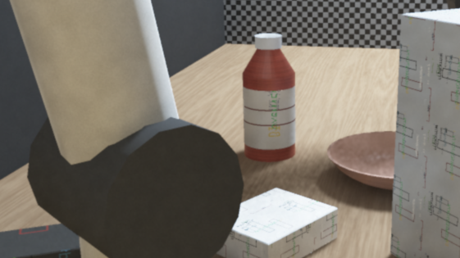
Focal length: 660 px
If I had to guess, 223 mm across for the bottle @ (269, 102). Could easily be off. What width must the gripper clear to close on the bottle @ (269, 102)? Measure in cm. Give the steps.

Depth ≈ 73.6 cm
Endpoints: (243, 97), (294, 97)
Size in the image = 294 - 243 = 51 px
Real size = depth × size in the image / focal length = 73.6 × 51 / 660 = 5.7 cm
